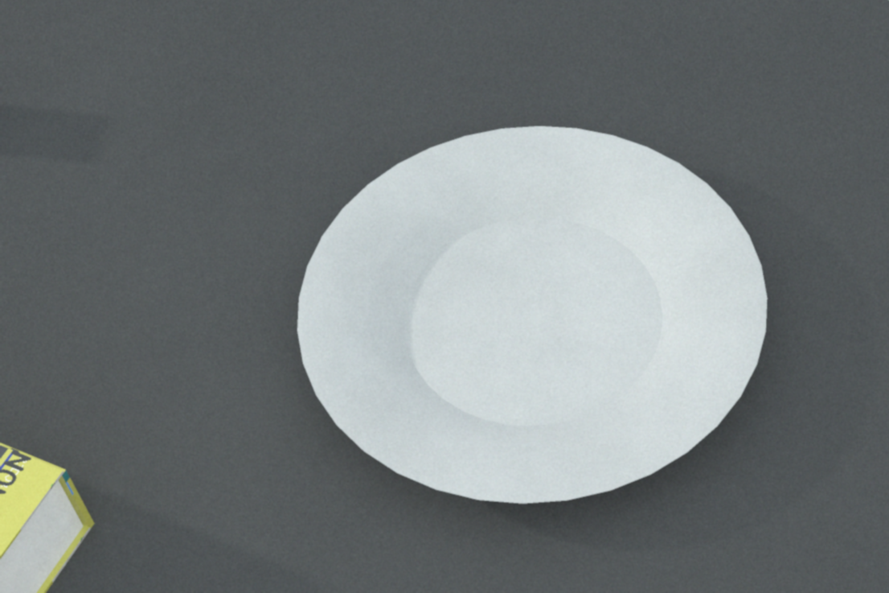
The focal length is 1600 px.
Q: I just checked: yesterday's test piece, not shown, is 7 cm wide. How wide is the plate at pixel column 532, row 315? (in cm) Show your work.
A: Distance from the camera ≈ 51.2 cm
Edge pixels: (297, 331), (766, 297)
Apparent span = √((766 - 297)² + (331 - 297)²) = 470 px
True span = distance from the camera · apparent span / focal length = 51.2 · 470 / 1600 = 15.0 cm
